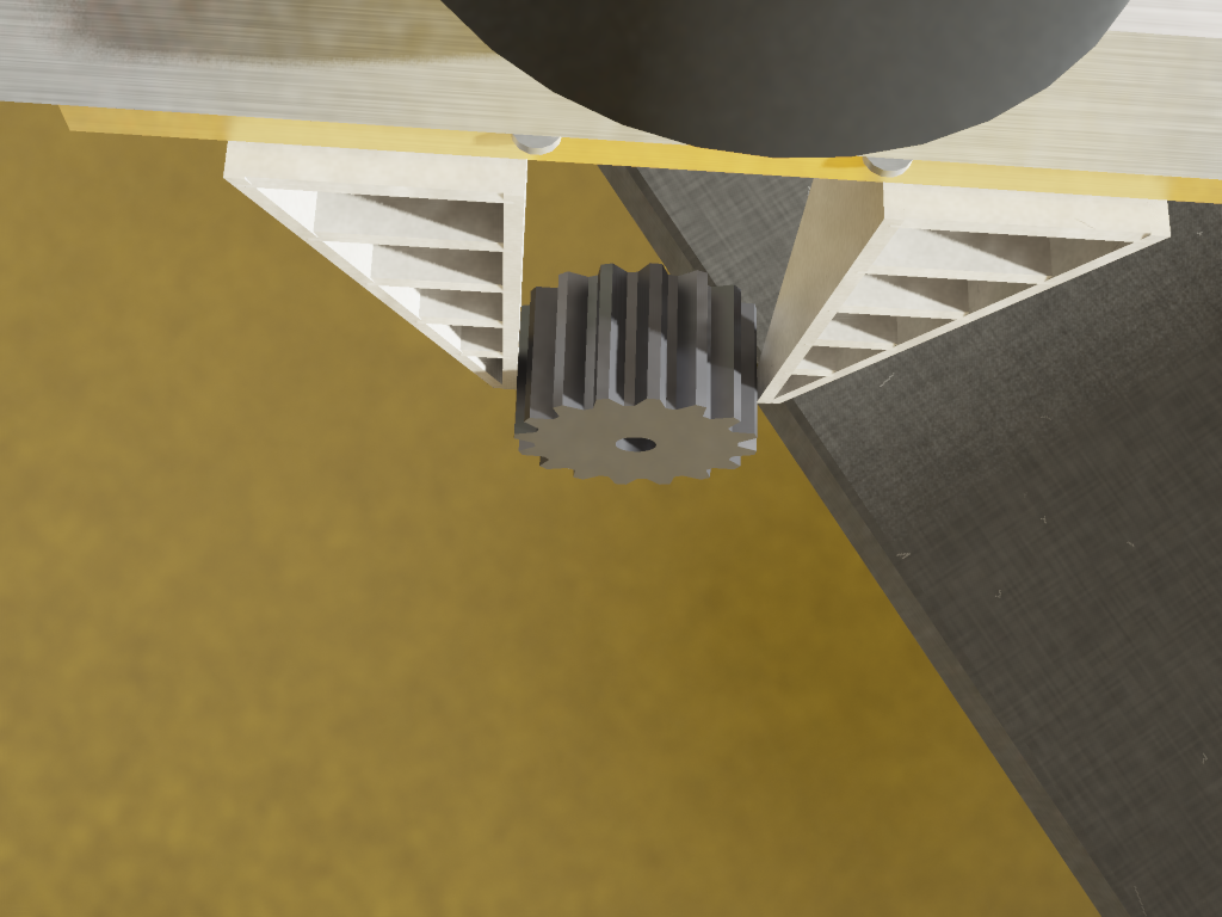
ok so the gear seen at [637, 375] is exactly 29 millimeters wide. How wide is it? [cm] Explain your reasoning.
Actual size ~ 2.9 cm, as given
No estimate is needed, so the answer is 2.9 cm.
